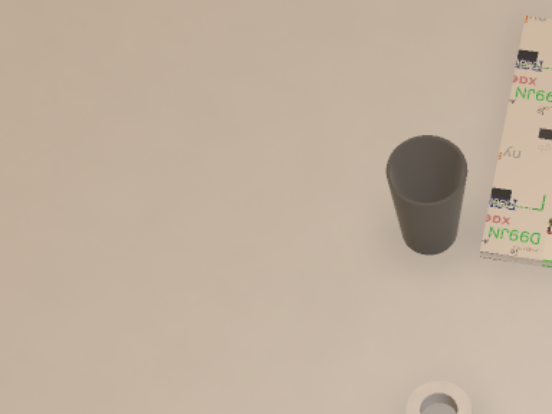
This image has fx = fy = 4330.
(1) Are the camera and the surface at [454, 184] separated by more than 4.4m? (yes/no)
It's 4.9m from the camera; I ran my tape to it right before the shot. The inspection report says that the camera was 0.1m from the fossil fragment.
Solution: yes
